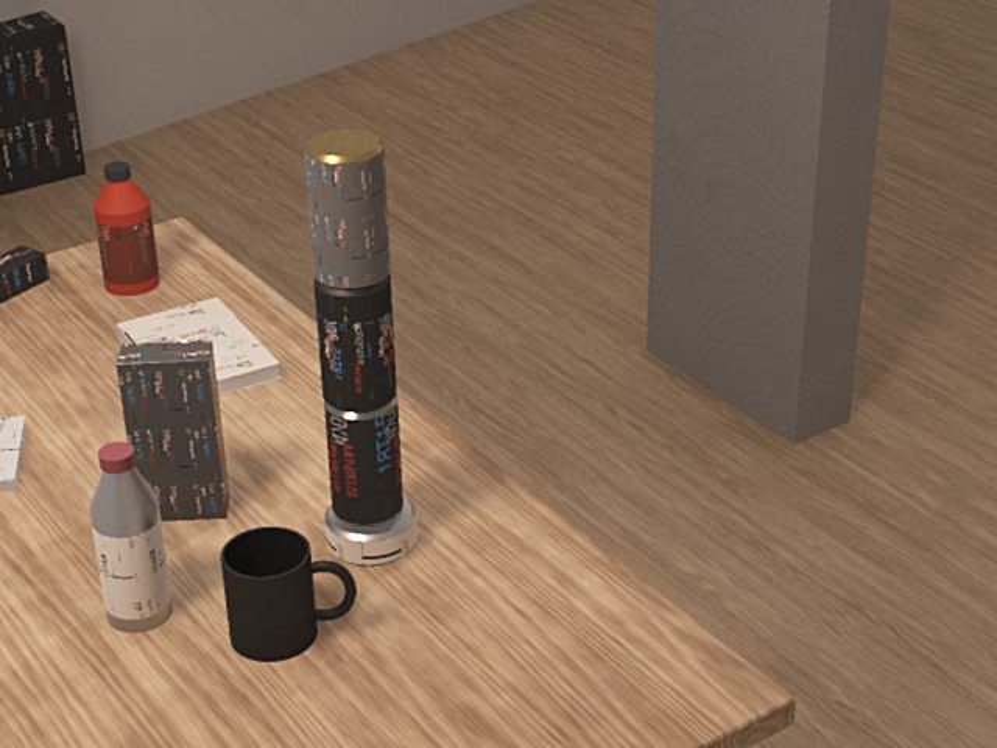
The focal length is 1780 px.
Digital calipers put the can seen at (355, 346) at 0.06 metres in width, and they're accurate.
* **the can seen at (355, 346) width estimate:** 0.06 metres
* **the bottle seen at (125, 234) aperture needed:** 0.06 metres
